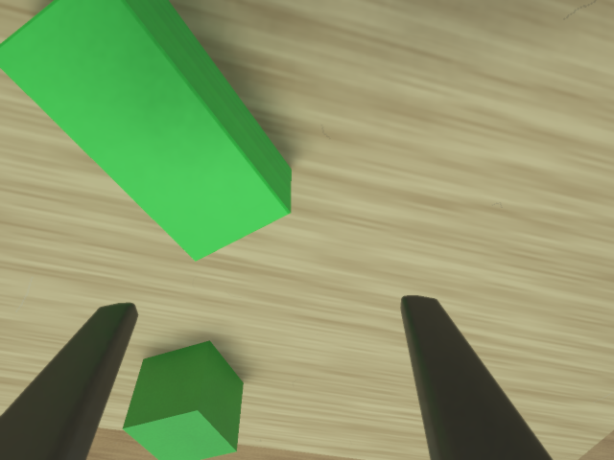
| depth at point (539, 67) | 0.13 m |
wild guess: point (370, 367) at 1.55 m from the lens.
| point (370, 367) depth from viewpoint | 0.21 m |
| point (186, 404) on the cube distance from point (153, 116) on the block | 0.11 m |
